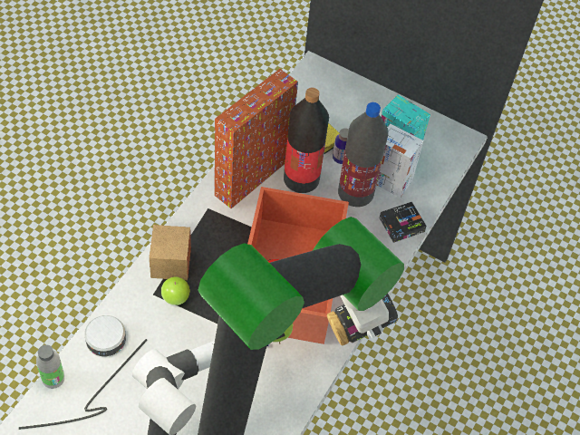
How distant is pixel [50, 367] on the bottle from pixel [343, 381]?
around 1.02 meters
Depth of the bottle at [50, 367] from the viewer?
around 1.99 meters
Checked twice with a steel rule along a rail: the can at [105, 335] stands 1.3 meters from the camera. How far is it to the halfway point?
0.65 meters
